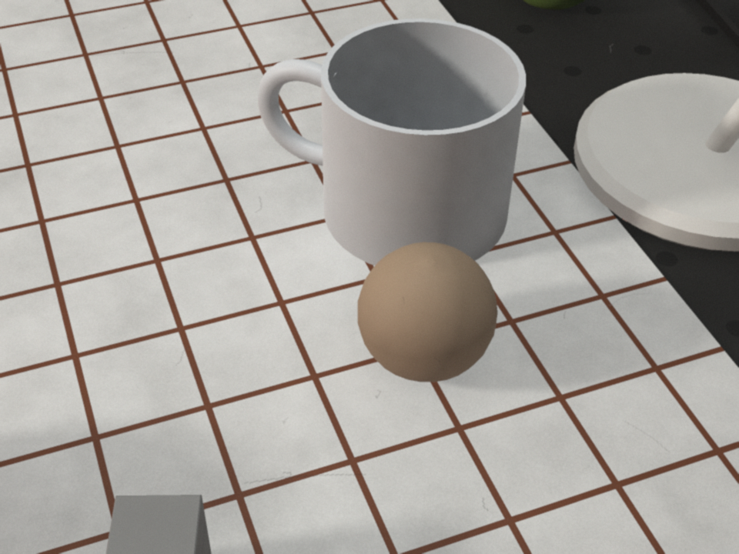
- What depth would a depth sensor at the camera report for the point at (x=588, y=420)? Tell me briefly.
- It's about 43.5 centimetres away.
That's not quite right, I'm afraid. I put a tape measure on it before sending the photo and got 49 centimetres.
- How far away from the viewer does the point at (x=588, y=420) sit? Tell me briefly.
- 49 centimetres.
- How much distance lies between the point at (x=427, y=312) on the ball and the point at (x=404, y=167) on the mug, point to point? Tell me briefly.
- I get 8.3 centimetres.
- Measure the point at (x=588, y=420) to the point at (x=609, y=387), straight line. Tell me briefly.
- It comes to 2.3 centimetres.
